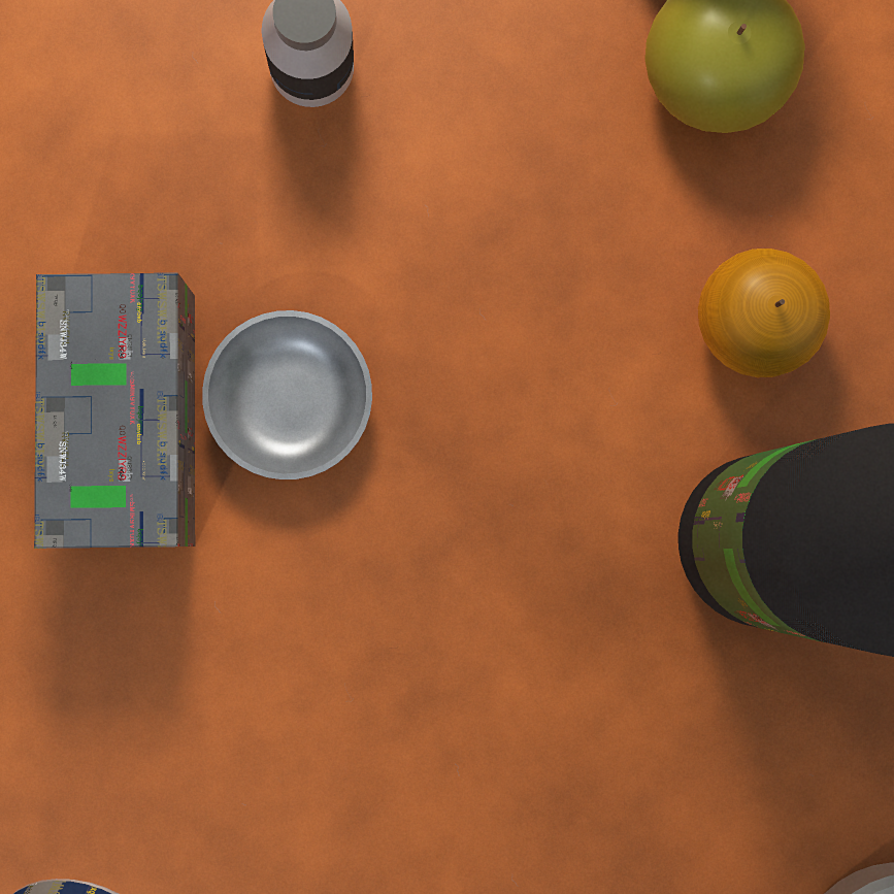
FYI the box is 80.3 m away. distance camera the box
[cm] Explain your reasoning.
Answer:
80.3 m can't be right, so I'll go by the picture.
Physical size ≈ 12.9 cm
Edge pixels: (114, 273), (114, 547)
Size in the image = 547 − 273 = 274 px
Focal length ≈ 1700 px
Depth = focal length × physical size / size in the image = 1700 × 12.9 / 274 = 80.0 cm
